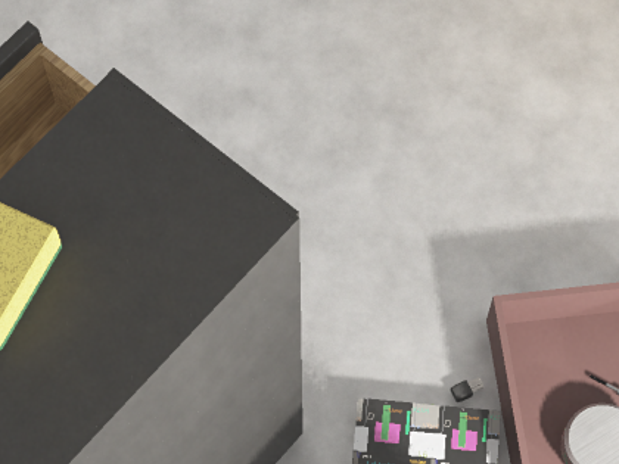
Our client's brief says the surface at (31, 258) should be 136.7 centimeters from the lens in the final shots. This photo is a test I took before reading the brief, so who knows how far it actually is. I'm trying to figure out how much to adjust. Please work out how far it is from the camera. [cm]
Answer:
approx. 116.3 centimeters
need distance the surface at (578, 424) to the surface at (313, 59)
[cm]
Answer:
approx. 54.6 centimeters
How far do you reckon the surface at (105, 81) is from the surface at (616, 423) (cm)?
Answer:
approx. 73.3 centimeters
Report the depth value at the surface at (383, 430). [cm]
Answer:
approx. 170.5 centimeters
